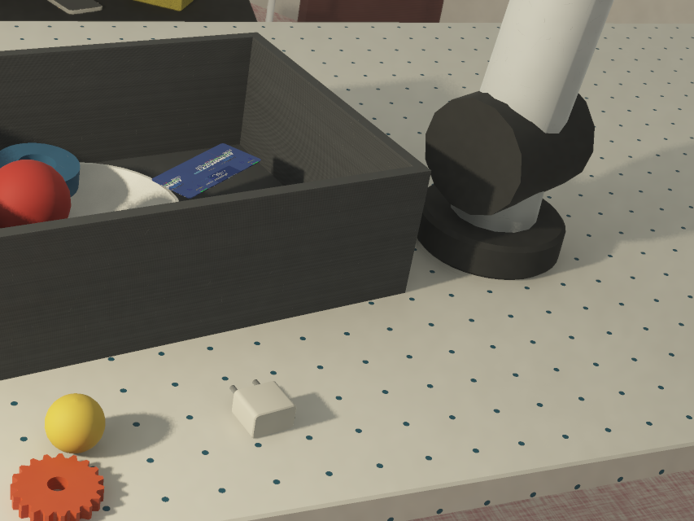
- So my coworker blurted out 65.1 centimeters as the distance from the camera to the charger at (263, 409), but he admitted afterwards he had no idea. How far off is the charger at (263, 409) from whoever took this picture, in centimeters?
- 84.6 centimeters
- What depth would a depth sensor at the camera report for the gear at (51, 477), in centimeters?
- 77 centimeters
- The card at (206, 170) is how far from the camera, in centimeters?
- 107.6 centimeters
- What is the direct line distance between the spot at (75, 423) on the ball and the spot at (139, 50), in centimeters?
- 45 centimeters
